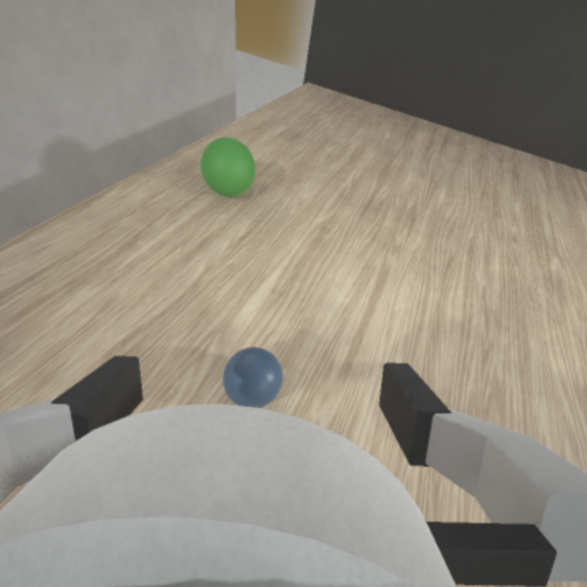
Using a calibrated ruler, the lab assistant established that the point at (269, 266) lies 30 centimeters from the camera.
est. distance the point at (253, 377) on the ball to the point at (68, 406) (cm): 10.7
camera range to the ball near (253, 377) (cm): 18
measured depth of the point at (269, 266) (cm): 30
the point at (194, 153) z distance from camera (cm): 42.1
